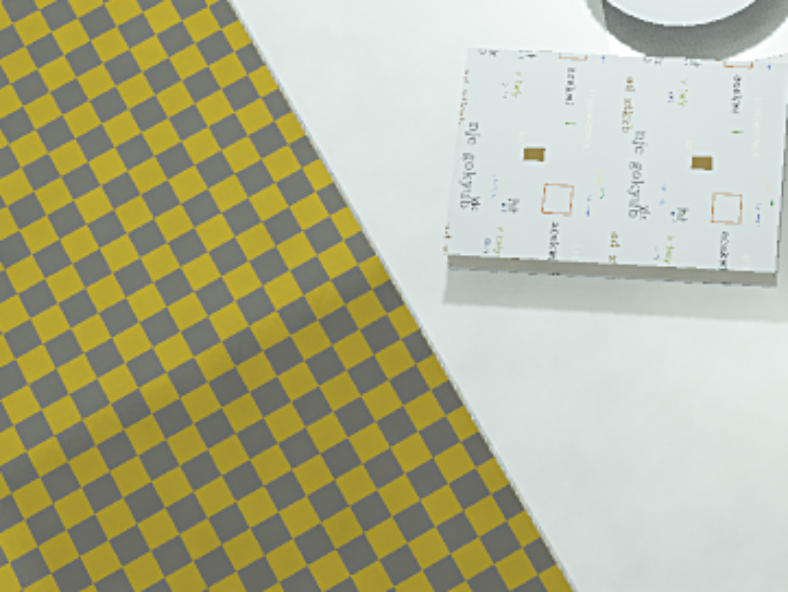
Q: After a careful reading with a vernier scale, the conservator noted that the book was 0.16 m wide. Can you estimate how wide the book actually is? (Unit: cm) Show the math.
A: Real span: about 16.0 cm (from the question)
No estimate is needed, so the answer is 16.0 cm.
